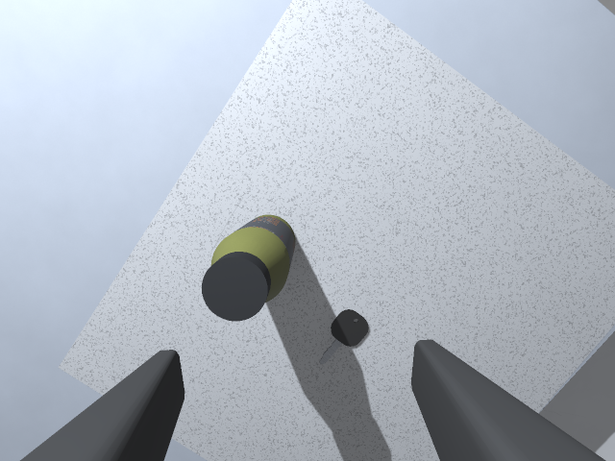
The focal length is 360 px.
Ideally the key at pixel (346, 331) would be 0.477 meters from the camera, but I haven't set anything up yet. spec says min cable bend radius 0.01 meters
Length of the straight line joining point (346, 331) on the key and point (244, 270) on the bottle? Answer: They're about 0.164 meters apart.
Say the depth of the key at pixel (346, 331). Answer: Its depth is about 0.301 meters.
